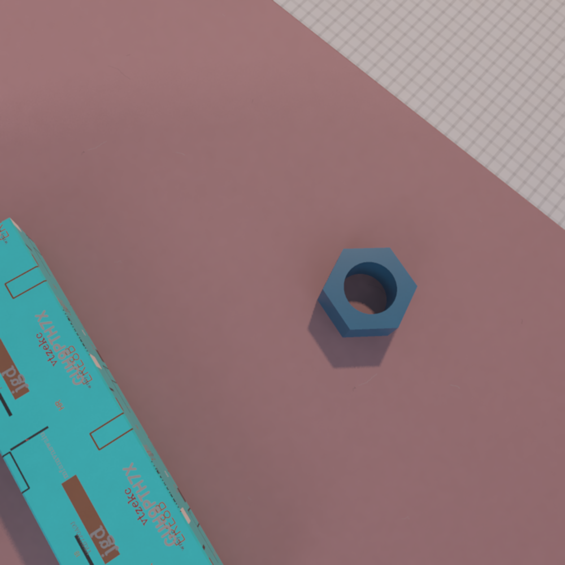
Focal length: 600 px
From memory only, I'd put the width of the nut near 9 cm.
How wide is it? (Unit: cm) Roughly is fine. 4 cm
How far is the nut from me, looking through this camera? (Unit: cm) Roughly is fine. 29 cm
